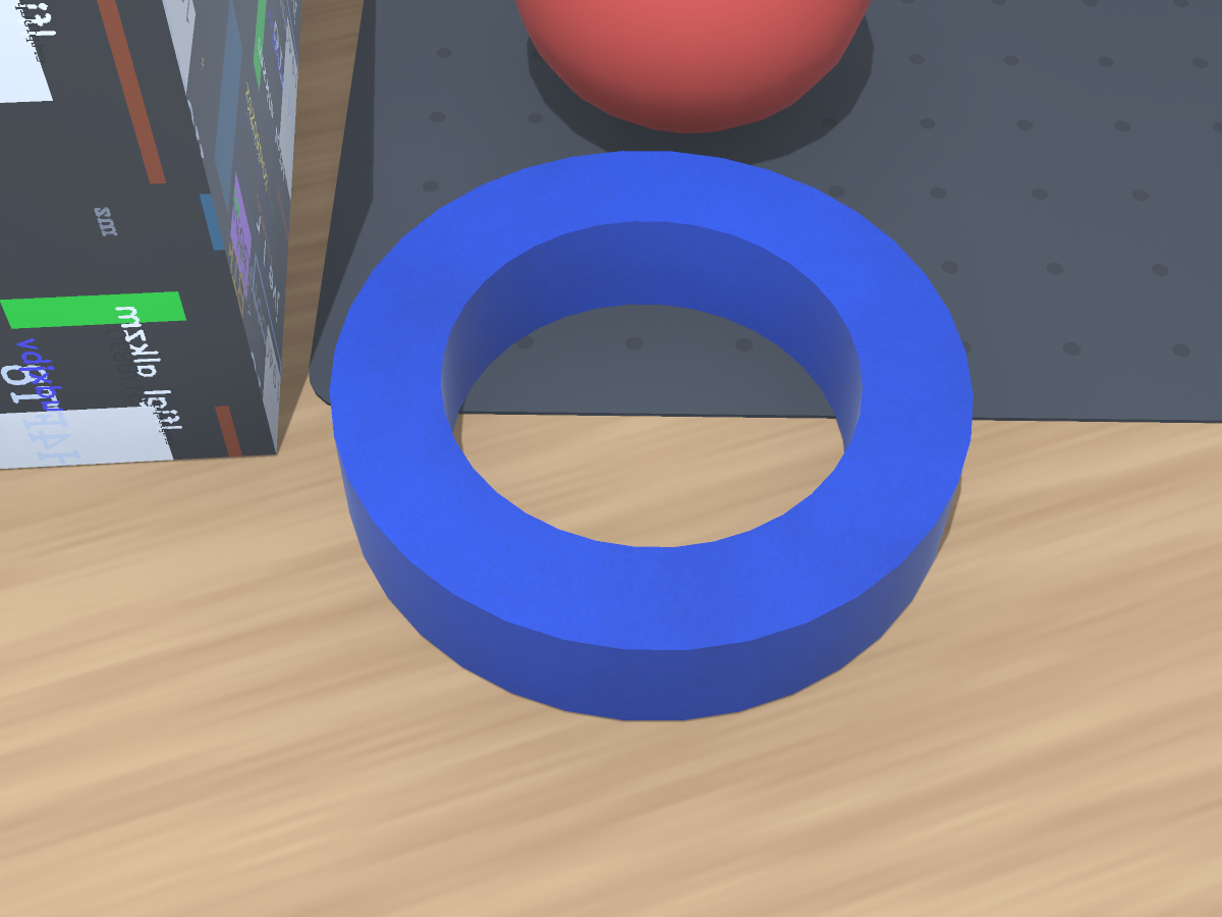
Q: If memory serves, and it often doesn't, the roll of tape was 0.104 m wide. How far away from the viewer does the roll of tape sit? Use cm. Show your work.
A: Actual span ~ 11.2 cm
Endpoints: (334, 435), (970, 435)
Span in pixels = 970 - 334 = 636 px
Focal length ~ 1650 px
Depth = focal length * actual span / span in pixels = 1650 * 11.2 / 636 = 29.1 cm
